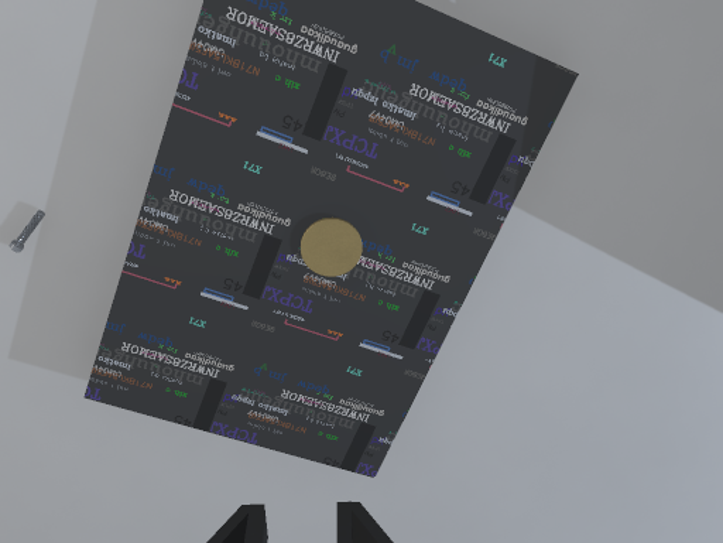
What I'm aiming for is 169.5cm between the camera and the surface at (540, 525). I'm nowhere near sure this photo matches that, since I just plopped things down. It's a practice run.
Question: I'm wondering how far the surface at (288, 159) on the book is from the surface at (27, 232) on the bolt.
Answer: Around 10.1cm

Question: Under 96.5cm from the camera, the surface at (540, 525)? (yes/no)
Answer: Yes

